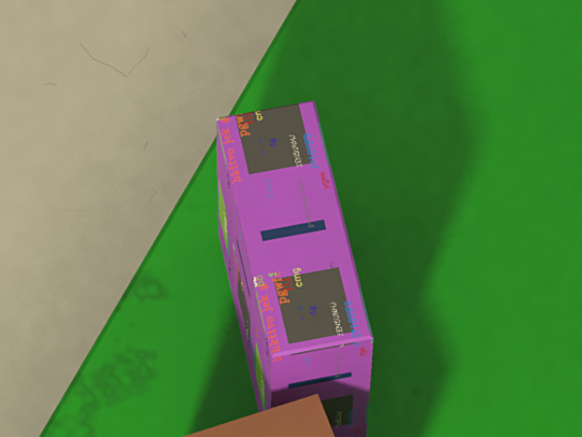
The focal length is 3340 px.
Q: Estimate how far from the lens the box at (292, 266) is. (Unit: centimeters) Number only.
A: 93
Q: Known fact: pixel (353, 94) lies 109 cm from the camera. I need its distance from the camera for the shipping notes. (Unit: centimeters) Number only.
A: 109
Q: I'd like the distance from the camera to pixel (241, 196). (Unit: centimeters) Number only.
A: 98.4
